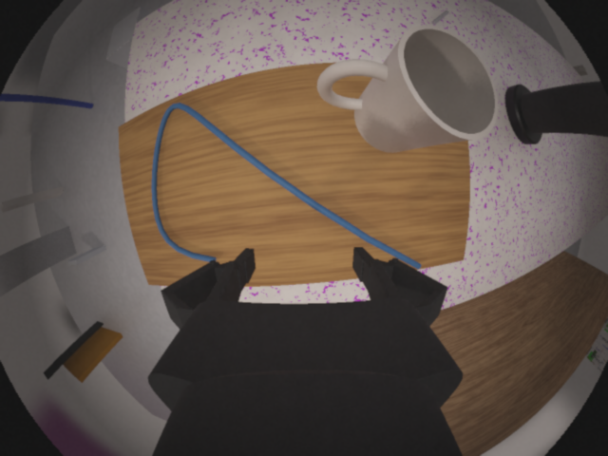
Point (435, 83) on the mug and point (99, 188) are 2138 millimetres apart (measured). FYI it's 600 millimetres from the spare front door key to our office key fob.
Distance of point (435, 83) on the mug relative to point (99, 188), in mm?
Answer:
2138 millimetres.
